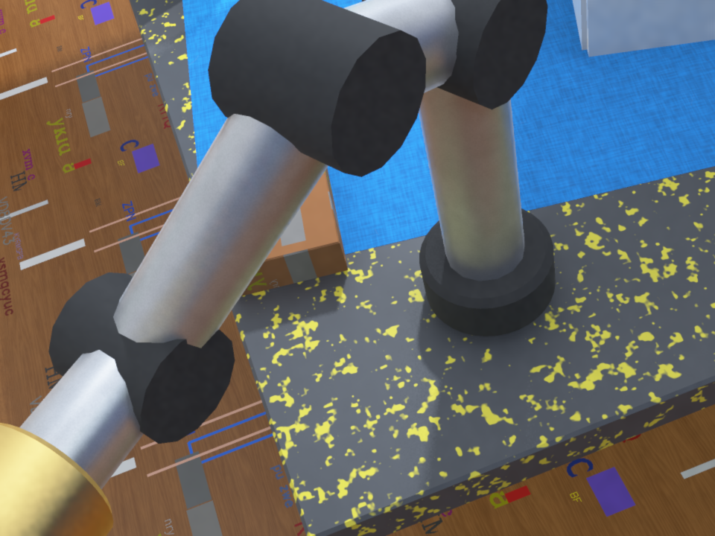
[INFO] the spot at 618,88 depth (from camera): 71.4 centimetres
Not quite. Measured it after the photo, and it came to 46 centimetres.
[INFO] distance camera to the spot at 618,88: 46 centimetres
